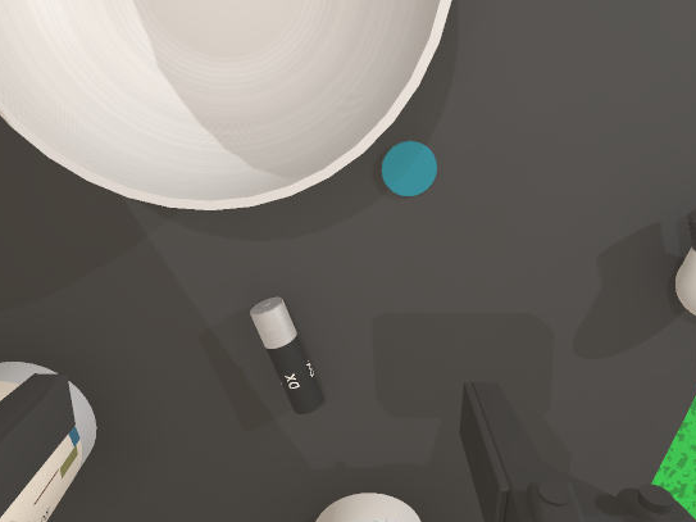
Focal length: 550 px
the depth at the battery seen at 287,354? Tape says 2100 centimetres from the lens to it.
I think there's been a mix-up: it looks like 22.4 centimetres, not 2100 centimetres.

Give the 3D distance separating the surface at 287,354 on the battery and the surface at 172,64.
Around 11.7 centimetres.

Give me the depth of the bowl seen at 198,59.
Roughly 19.4 centimetres.

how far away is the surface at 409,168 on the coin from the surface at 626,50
approx 8.8 centimetres

